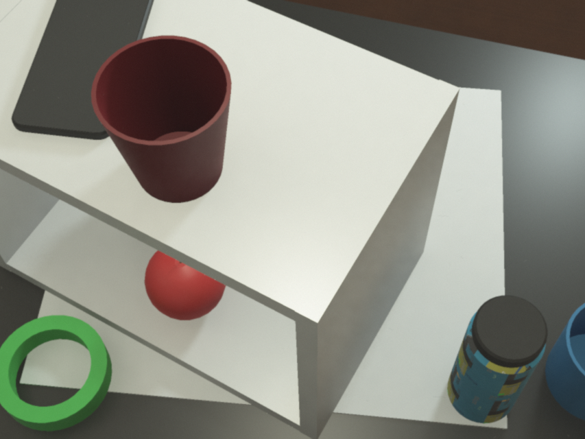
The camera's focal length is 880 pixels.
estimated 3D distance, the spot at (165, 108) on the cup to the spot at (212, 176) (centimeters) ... 6.4
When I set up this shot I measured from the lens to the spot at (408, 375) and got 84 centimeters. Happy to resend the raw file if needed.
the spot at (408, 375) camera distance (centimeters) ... 84
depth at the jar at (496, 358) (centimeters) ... 68.9
